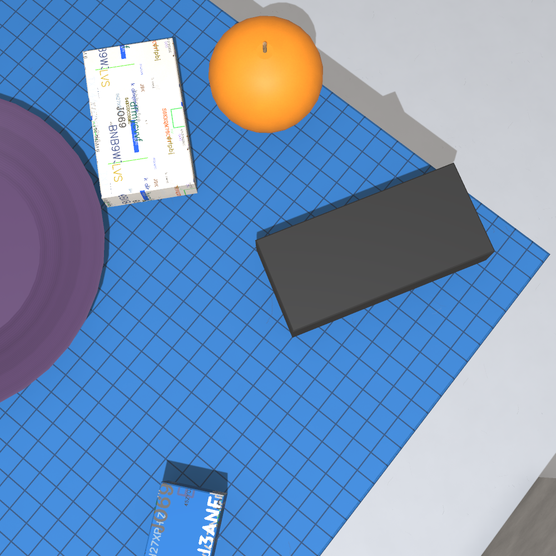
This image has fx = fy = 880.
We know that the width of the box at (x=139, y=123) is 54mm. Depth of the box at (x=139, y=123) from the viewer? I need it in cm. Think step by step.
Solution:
Actual size ~ 5.4 cm, as given
Edge pixels: (93, 129), (185, 115)
Apparent size = sqrt((185 - 93)**2 + (129 - 115)**2) = 93 px
Distance = focal length * actual size / apparent size = 880 * 5.4 / 93 = 51.1 cm
